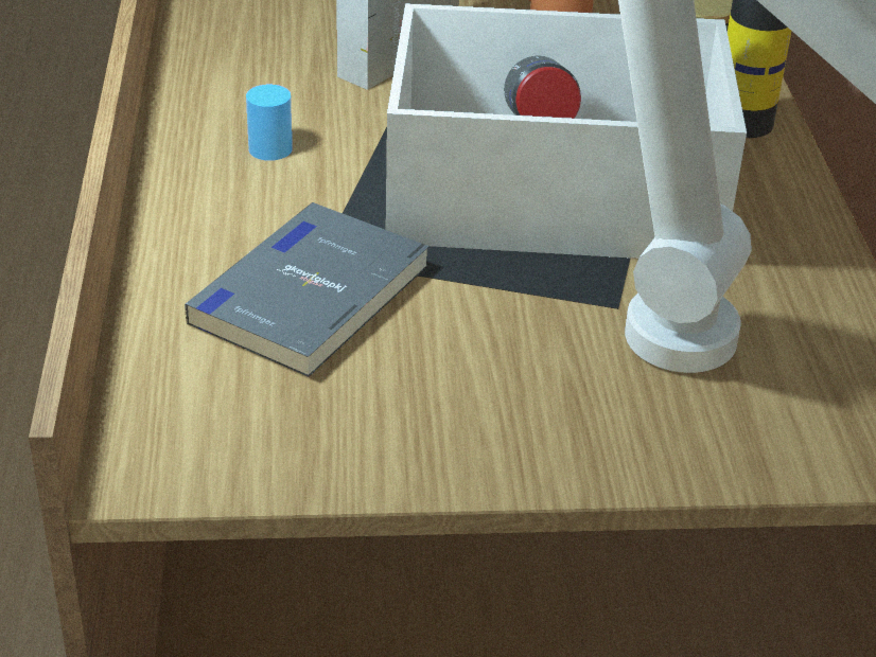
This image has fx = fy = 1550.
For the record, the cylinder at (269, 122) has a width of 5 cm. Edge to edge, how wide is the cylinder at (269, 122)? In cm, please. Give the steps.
Real span: about 5.0 cm (your figure)
There's nothing to calculate: the width is 5.0 cm.
